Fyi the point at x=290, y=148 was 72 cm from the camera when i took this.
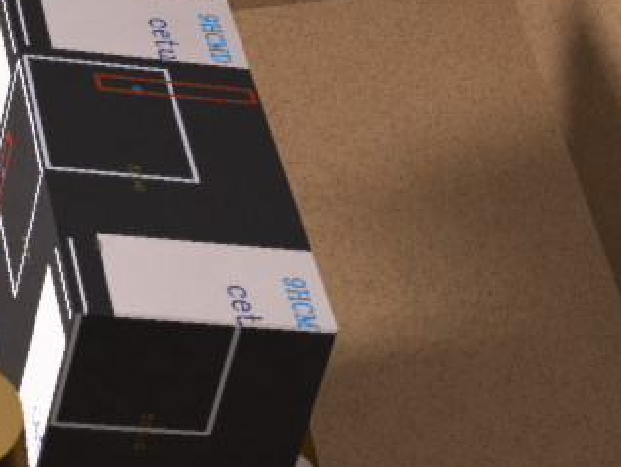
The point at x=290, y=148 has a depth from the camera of 72 cm.
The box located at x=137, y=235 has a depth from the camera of 52.3 cm.
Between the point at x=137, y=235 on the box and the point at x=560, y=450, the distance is 16.5 cm.
